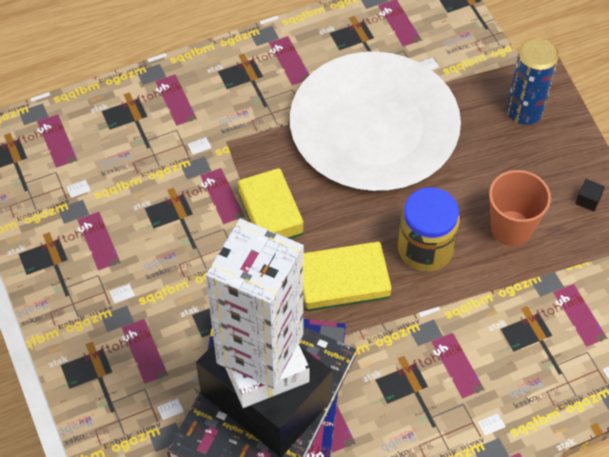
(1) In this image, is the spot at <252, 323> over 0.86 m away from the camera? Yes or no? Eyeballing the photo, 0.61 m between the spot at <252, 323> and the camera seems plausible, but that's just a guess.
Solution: Yes.
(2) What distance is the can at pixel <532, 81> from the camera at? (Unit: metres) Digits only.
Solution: 1.75
